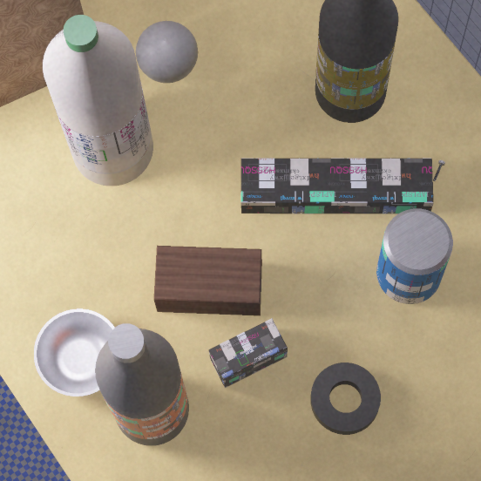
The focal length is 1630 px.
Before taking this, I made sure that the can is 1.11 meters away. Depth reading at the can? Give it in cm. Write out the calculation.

Depth = 111.0 cm (from the question)
Answer: 111.0 cm
